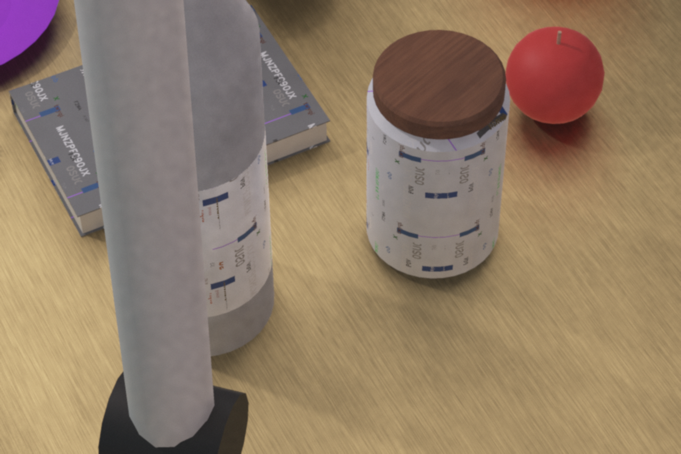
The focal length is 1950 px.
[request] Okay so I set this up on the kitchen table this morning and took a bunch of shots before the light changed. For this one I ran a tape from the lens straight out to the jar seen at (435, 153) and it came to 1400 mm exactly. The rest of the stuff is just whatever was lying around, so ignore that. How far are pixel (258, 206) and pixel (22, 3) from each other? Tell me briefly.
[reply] 428 mm
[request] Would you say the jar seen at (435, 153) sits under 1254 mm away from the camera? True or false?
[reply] false
